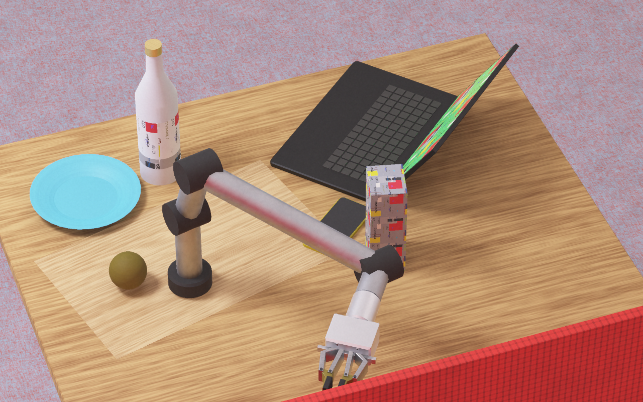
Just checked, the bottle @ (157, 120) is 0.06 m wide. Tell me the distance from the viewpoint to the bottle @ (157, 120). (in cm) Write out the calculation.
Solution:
Physical size ≈ 6.0 cm (as stated)
Endpoints: (136, 113), (178, 110)
Apparent size = √((178 − 136)² + (113 − 110)²) = 42 px
Focal length ≈ 2490 px
Depth = focal length × physical size ÷ apparent size = 2490 × 6.0 ÷ 42 = 355.7 cm
